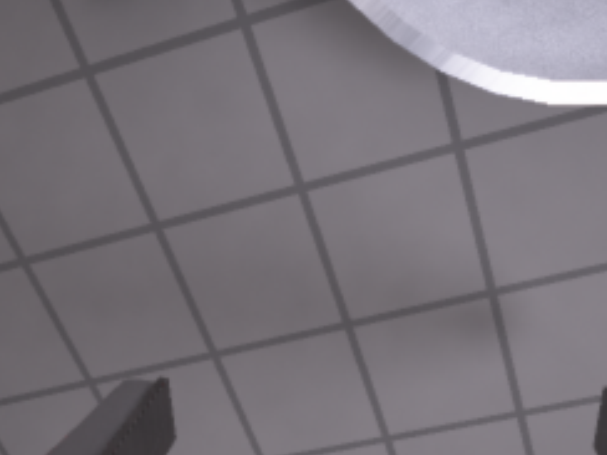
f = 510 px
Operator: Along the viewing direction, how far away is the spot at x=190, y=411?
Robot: approximately 14.9 cm
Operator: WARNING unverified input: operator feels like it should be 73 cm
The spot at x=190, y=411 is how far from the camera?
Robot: approximately 14.9 cm
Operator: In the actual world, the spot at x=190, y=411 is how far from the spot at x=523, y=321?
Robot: approximately 9.4 cm
